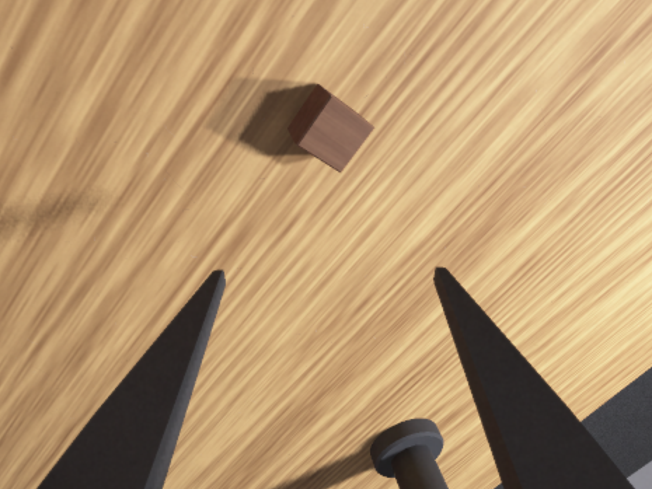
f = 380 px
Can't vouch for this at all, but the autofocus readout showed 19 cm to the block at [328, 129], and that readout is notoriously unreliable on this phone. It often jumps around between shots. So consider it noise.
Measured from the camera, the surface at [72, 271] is 25.8 cm away.
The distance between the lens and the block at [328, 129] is 21 cm.
